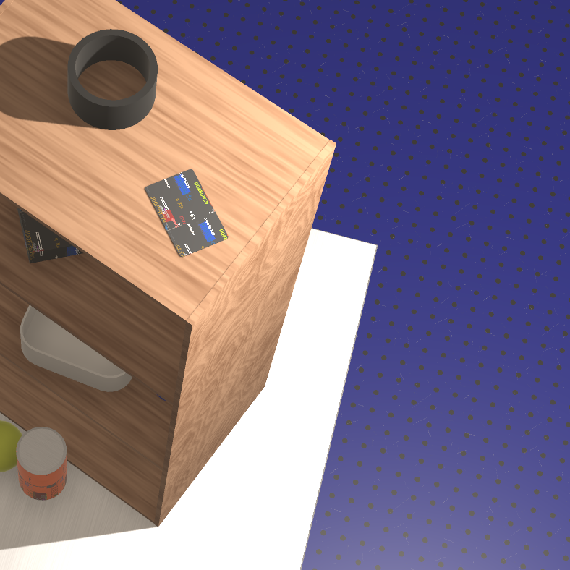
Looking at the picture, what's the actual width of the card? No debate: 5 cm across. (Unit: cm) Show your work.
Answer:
Actual size ≈ 5.0 cm, as given
No estimate is needed, so the answer is 5.0 cm.
